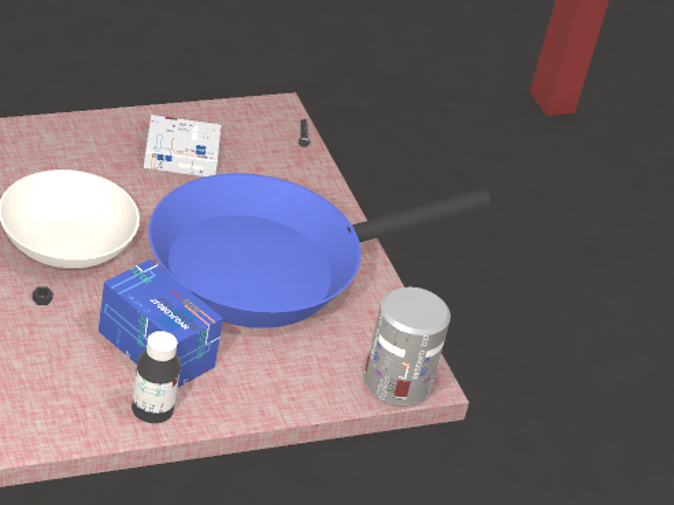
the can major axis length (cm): 13
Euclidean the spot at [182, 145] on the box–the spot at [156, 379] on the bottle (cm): 45
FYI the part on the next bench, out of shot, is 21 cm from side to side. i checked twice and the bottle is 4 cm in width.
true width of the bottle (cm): 4
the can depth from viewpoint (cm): 192
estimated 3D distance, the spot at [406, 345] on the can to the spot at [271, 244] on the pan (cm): 27
